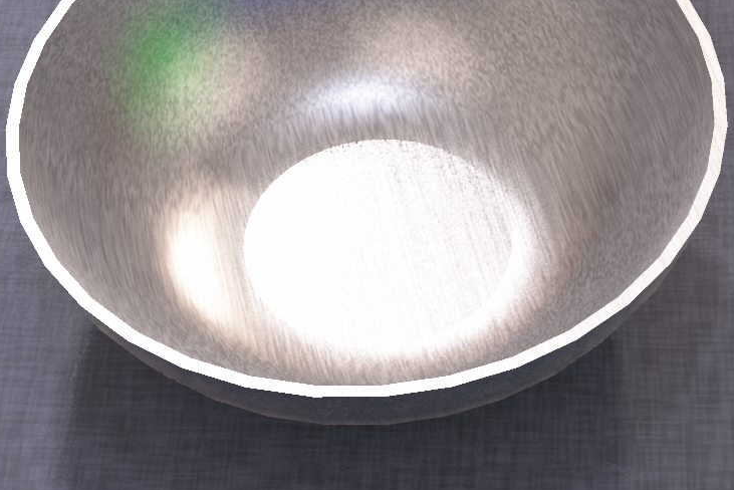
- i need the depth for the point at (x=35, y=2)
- Maybe 63.2 cm.
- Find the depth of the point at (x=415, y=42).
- Looks like 59.2 cm.
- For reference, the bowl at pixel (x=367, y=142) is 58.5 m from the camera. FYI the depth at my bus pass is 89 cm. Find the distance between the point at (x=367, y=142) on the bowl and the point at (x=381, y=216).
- I'd say 2.6 cm.
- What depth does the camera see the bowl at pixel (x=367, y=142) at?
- 58.5 m can't be right. It looks like about 58.5 cm.
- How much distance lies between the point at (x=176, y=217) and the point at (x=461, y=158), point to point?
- approx 7.7 cm
